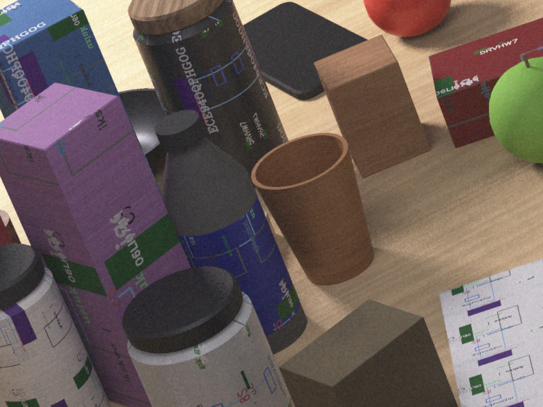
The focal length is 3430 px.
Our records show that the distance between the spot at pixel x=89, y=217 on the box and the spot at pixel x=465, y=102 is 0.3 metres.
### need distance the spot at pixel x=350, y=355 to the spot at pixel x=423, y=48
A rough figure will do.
About 0.5 metres.

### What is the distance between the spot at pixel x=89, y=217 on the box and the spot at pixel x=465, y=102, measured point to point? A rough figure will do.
0.3 metres.

